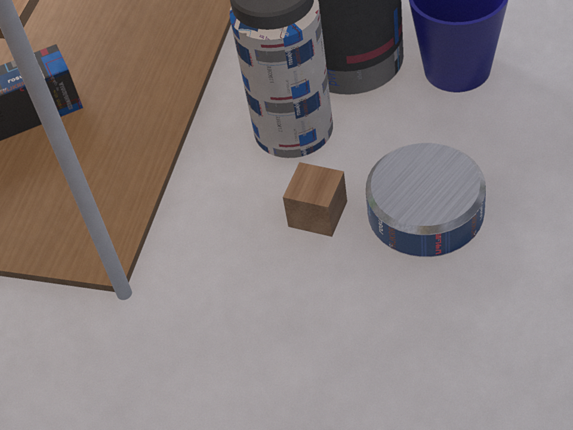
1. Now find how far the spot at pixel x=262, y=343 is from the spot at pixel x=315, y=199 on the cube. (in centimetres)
about 11 cm
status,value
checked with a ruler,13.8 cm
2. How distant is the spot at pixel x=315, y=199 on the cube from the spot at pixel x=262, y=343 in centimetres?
13.8 cm
